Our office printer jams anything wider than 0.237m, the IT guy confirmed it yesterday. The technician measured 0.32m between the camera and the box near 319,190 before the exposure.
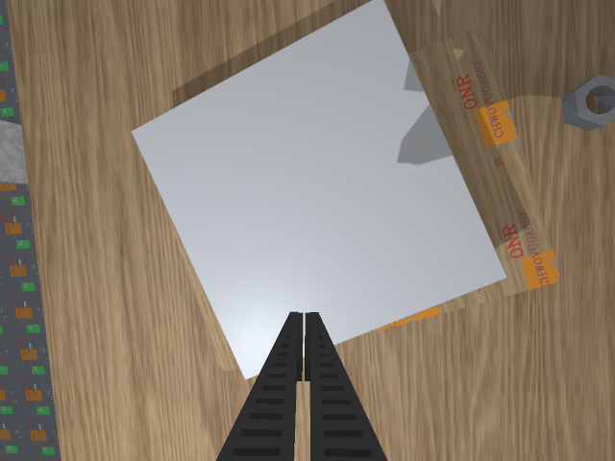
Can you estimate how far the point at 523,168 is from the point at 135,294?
0.495m
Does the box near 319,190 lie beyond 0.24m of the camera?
yes
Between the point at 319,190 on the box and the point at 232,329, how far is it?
0.166m
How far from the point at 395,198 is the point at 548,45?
0.248m
